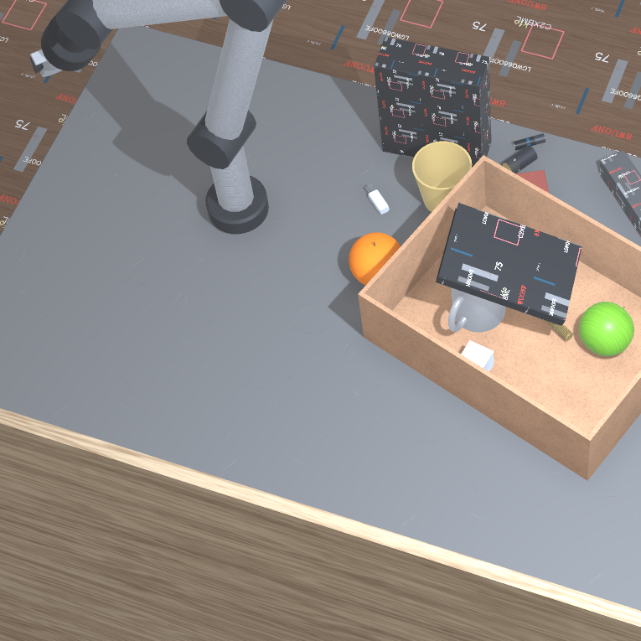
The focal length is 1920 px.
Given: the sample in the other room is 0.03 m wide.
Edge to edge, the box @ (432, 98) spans 0.17 m.
